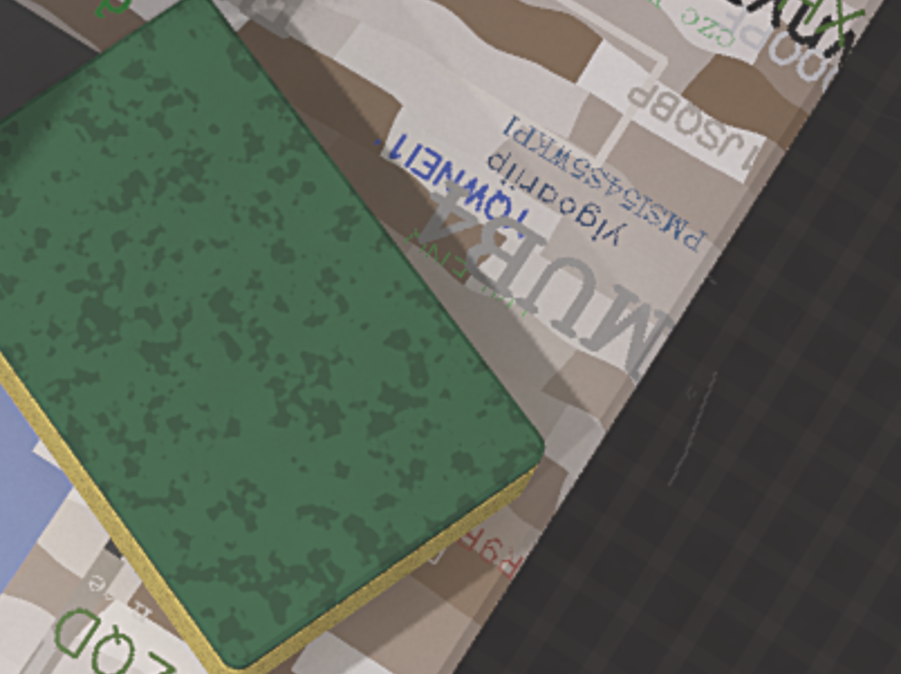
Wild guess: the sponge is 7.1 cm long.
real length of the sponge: 9.8 cm.
